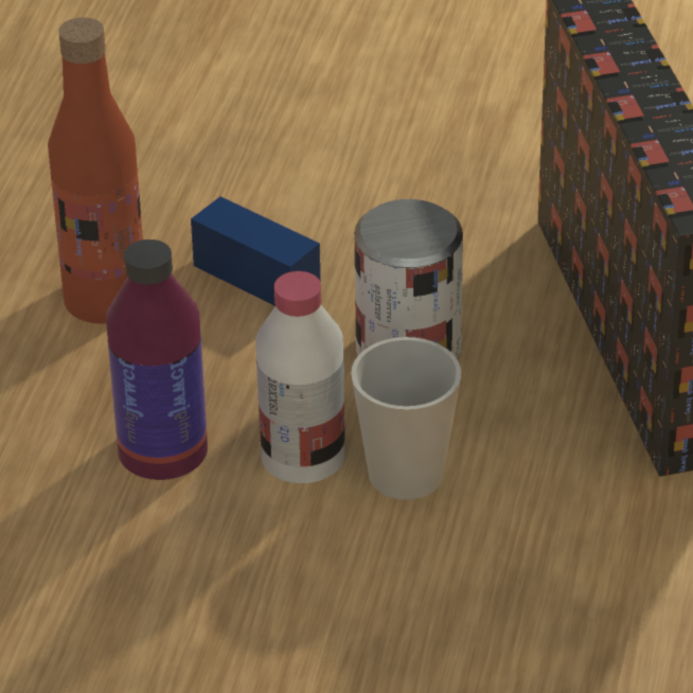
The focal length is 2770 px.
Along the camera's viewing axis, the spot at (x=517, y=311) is 2 m out.
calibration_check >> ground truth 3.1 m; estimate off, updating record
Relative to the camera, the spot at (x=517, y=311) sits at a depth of 3.1 m.
